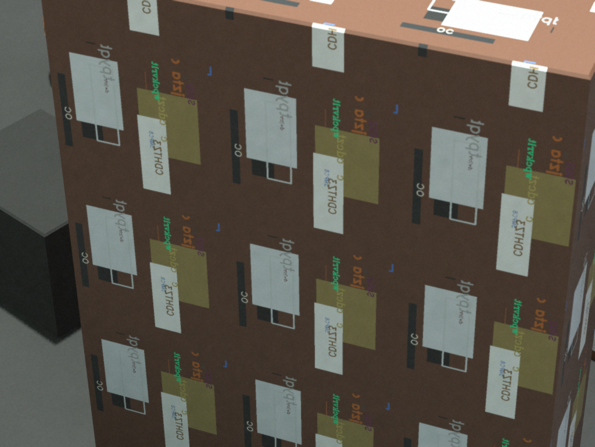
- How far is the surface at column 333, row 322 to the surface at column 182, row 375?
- My estimate is 6.7 centimeters.
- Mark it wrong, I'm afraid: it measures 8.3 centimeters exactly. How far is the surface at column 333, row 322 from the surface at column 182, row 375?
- 8.3 centimeters
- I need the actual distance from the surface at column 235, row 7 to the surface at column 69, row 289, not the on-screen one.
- 26.5 centimeters
